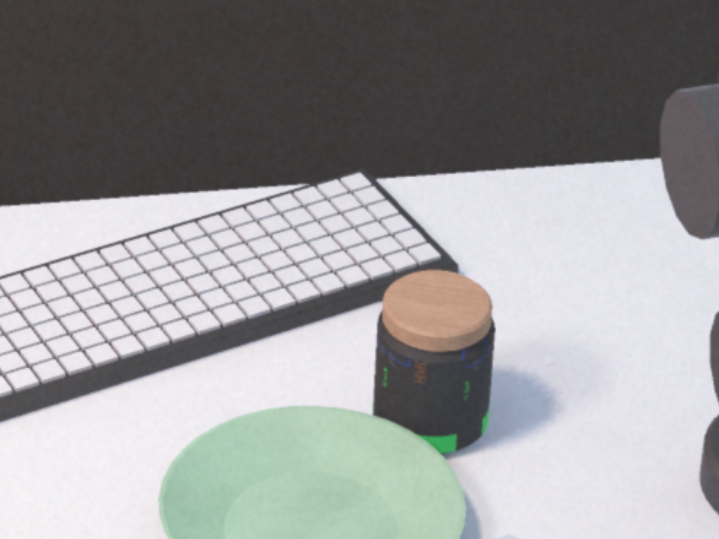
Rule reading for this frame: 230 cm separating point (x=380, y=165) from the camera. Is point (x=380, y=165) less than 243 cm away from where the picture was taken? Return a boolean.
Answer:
True
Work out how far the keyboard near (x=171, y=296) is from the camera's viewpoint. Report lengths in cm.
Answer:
192
